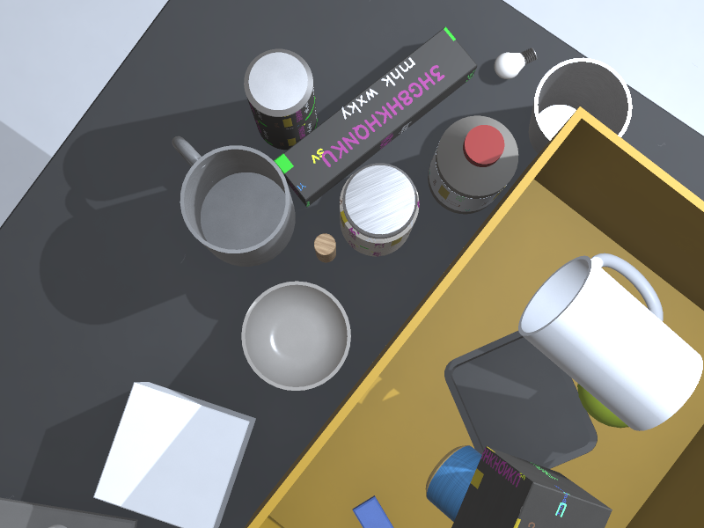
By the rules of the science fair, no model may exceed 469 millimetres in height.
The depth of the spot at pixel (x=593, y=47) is 1700 millimetres.
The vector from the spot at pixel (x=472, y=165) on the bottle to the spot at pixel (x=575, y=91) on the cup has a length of 155 millimetres.
